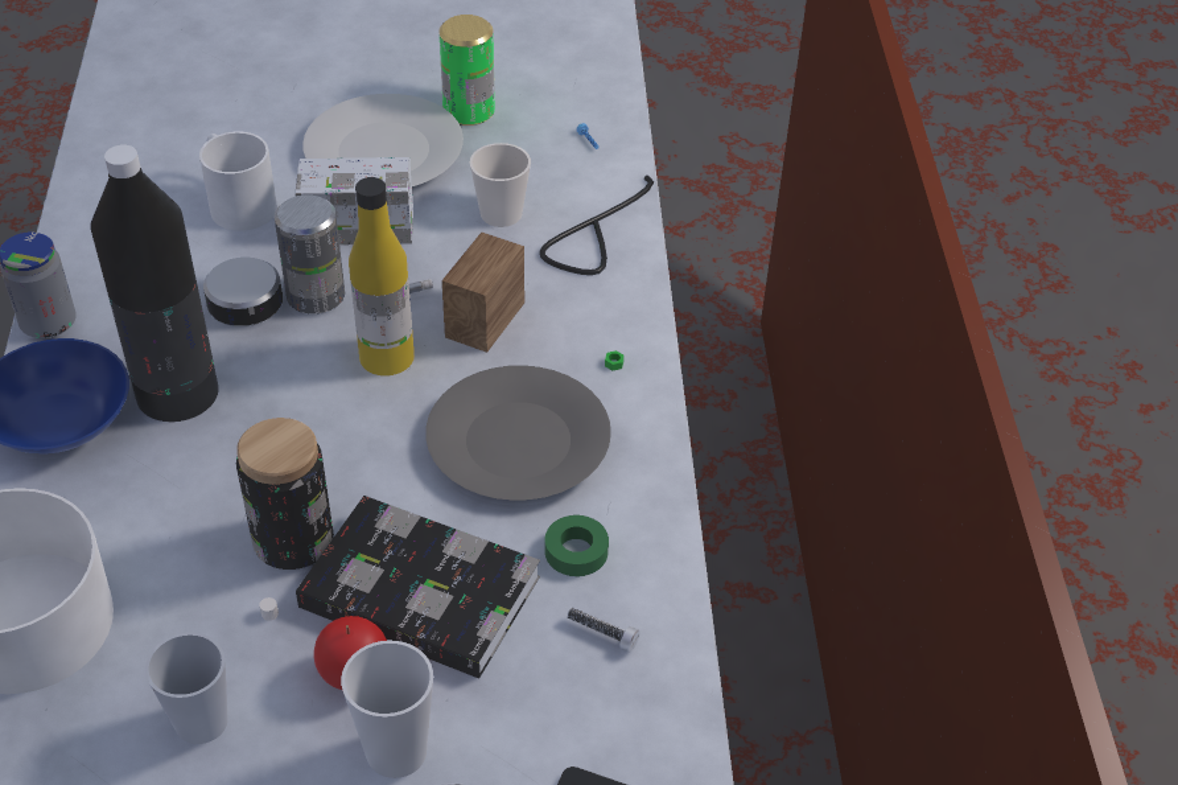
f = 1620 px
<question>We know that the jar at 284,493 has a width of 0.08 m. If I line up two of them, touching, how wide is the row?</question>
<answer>0.16 m.</answer>
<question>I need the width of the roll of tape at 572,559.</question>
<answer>0.06 m.</answer>
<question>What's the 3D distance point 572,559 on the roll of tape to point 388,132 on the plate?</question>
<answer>0.76 m.</answer>
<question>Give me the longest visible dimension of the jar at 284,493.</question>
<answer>0.16 m.</answer>
